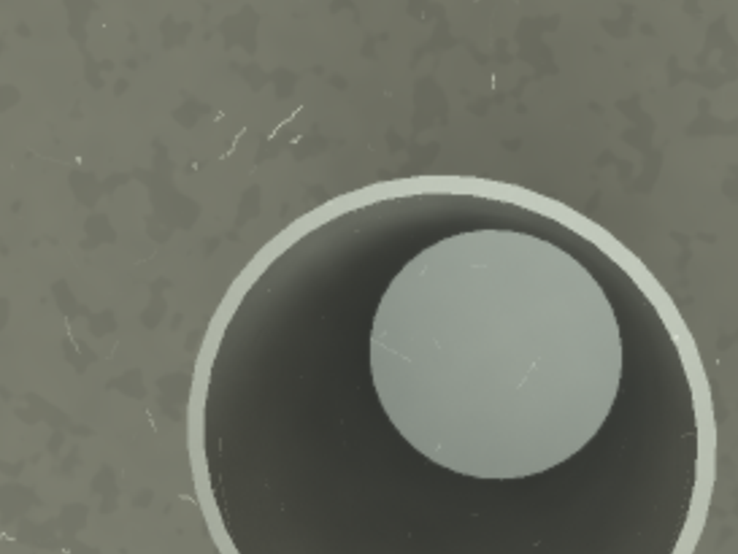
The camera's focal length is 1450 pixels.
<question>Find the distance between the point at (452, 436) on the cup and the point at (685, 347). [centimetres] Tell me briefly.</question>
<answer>Around 10.6 centimetres.</answer>
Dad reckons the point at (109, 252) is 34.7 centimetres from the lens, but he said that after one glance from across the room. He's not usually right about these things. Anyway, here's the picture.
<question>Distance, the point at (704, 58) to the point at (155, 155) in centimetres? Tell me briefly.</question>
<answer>Roughly 13 centimetres in a straight line.</answer>
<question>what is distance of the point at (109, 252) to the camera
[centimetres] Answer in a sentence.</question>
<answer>The camera is 35.1 centimetres from the point at (109, 252).</answer>
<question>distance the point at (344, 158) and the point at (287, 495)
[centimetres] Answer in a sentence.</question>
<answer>It's about 9 centimetres.</answer>
